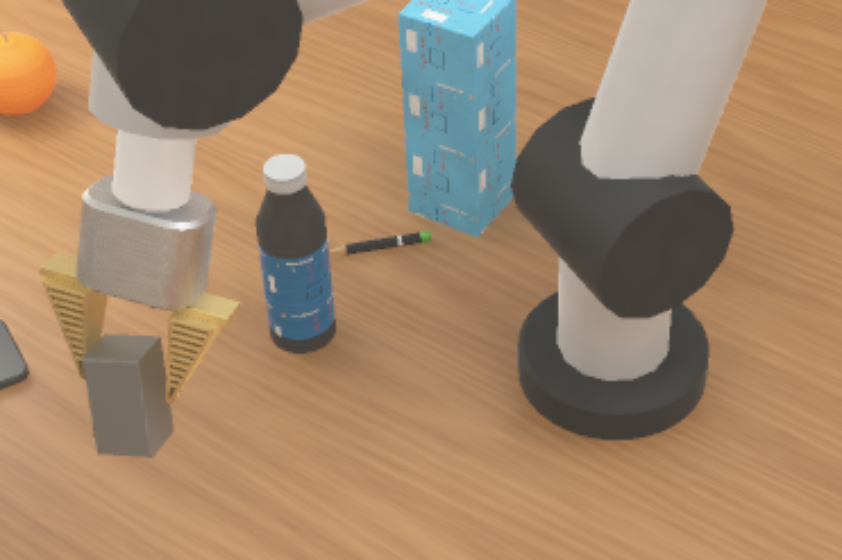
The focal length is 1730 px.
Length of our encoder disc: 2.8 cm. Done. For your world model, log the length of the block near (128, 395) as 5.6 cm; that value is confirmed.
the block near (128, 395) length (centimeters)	5.6
